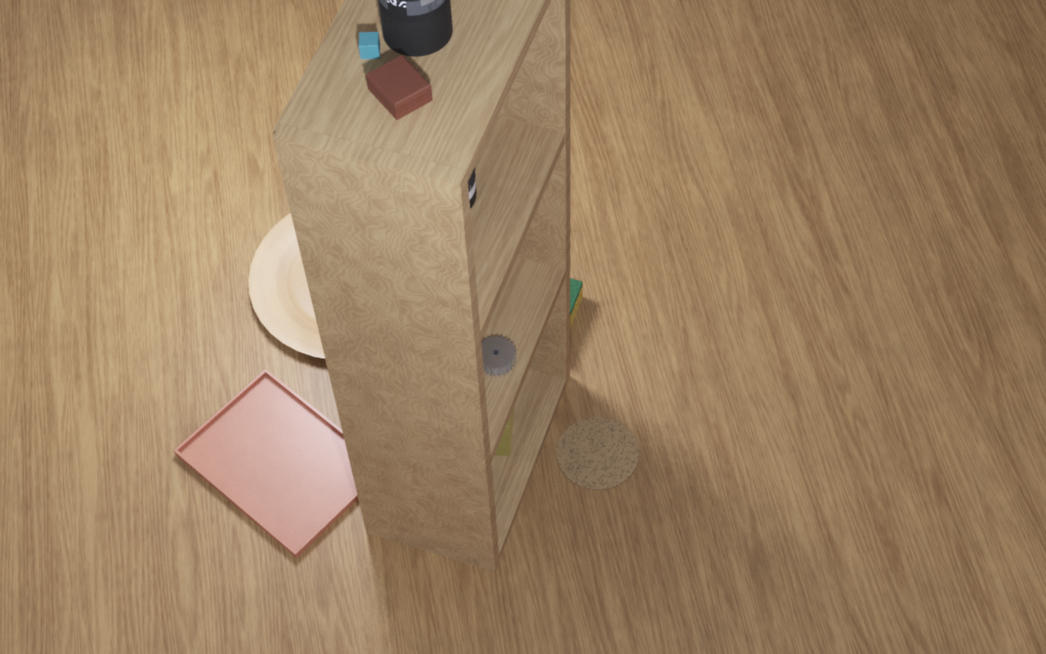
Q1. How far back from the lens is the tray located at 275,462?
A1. 1.94 metres

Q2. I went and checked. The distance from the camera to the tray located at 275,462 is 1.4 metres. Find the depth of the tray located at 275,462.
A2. 1.4 metres

